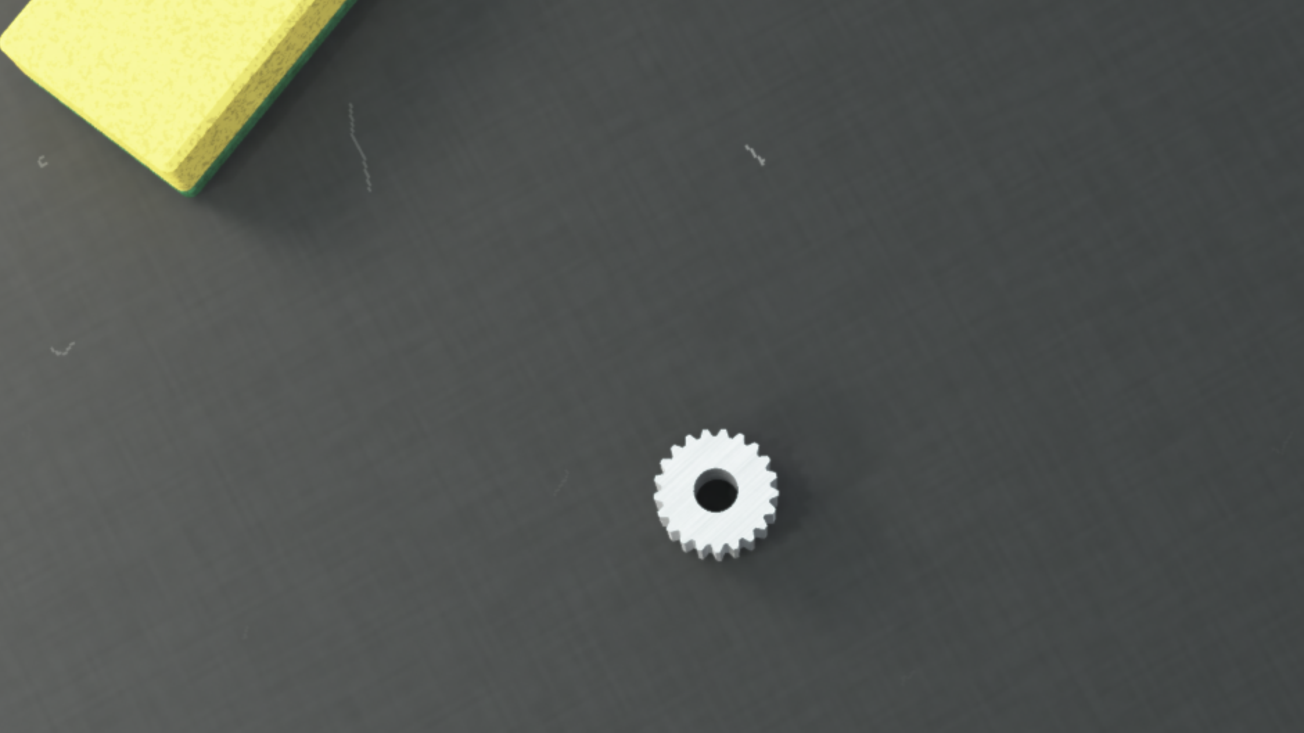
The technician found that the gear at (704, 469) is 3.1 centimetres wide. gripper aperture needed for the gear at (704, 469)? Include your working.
Real size = 3.1 cm (as stated)
No estimate is needed, so the answer is 3.1 cm.
